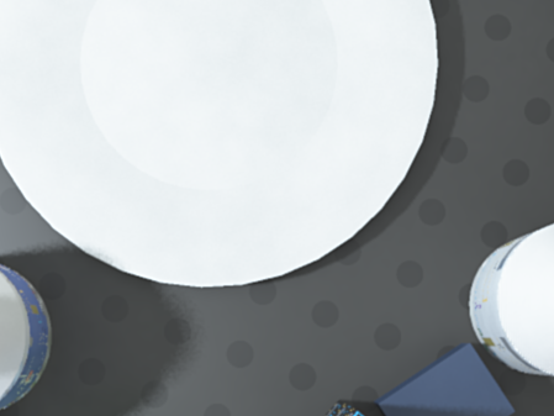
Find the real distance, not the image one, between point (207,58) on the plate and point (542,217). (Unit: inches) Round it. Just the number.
6
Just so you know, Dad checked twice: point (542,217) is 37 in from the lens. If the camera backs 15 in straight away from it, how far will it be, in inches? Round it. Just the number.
52
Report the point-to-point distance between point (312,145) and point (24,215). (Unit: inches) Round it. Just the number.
5
